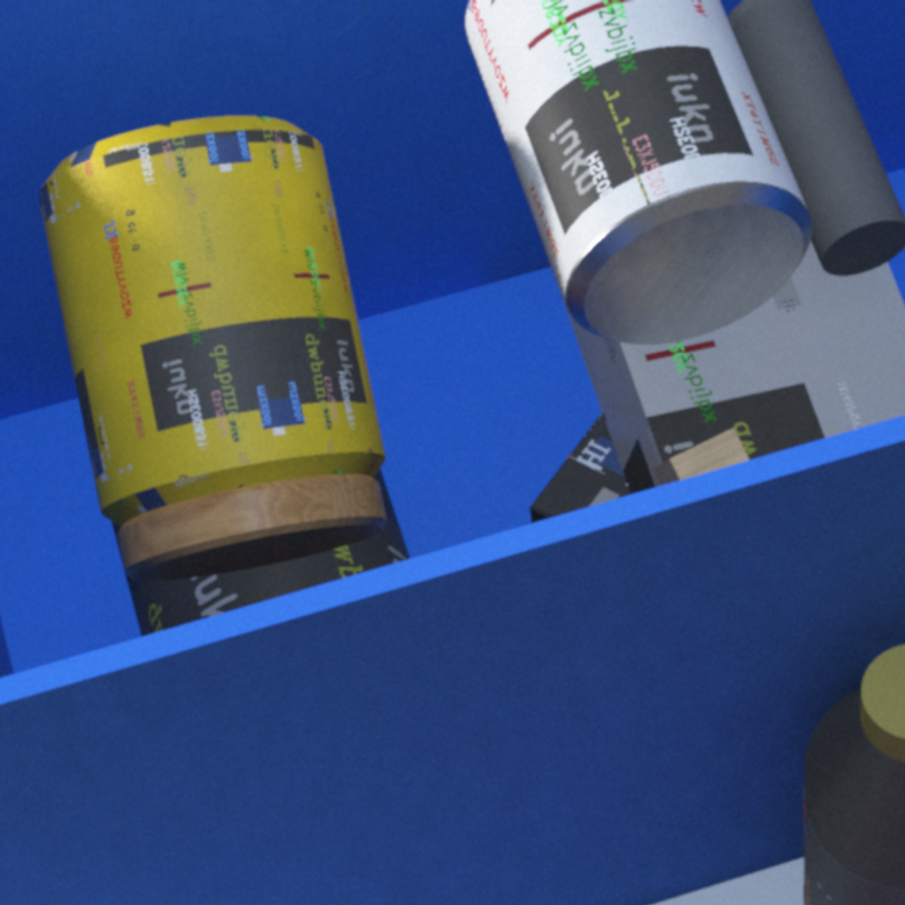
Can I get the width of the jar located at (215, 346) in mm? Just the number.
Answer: 81
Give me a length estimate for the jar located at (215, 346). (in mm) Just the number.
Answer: 131
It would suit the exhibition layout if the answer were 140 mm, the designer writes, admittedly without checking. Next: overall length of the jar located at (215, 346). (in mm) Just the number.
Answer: 131
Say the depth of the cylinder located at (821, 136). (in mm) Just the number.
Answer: 884
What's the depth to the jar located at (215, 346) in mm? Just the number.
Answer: 809
